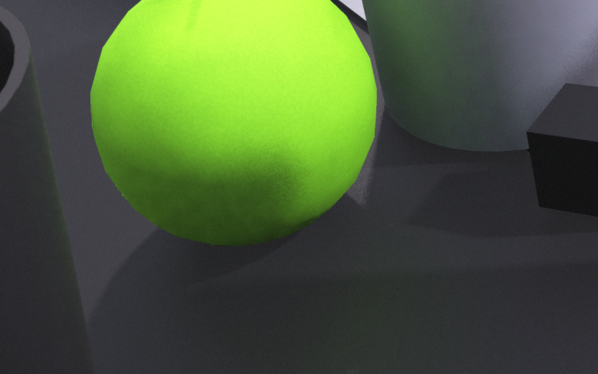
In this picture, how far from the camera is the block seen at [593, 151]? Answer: 41.2 cm
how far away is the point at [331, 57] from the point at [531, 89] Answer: 5.9 cm
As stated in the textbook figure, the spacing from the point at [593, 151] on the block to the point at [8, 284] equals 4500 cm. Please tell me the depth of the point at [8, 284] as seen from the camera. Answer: 31.9 cm
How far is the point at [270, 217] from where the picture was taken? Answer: 42.3 cm
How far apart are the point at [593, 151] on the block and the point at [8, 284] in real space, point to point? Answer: Roughly 15.9 cm. The 4500 cm figure must have the wrong number or unit.
